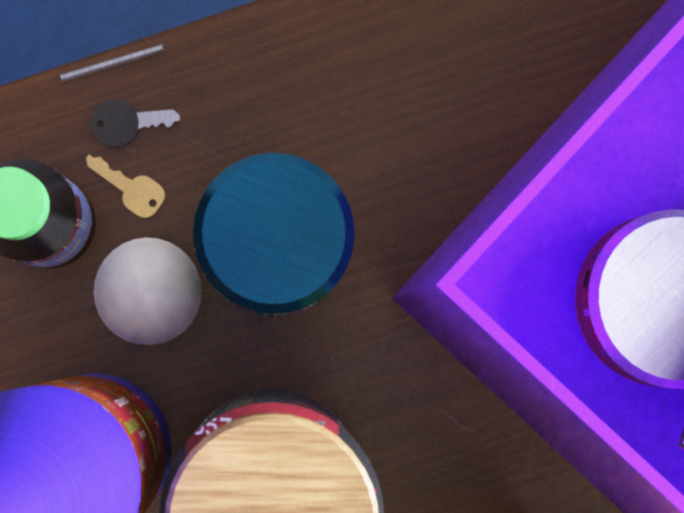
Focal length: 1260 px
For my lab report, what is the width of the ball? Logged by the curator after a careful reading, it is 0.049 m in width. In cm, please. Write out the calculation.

True span ≈ 4.9 cm (given)
Answer: 4.9 cm
